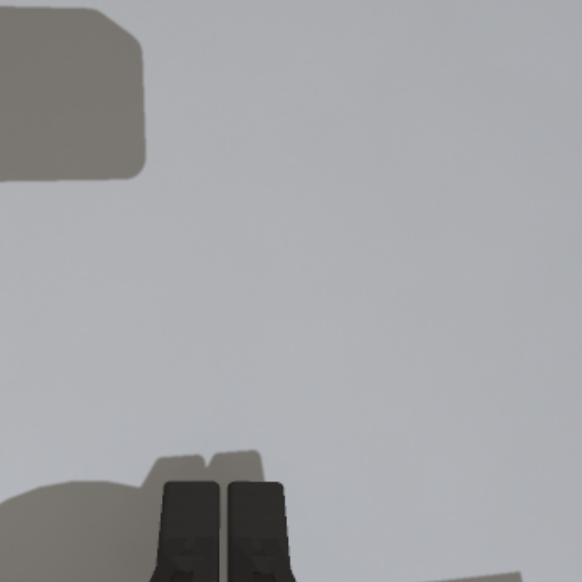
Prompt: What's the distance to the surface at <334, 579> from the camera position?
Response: 128 millimeters

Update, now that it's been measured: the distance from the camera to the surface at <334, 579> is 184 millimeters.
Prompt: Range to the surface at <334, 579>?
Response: 184 millimeters

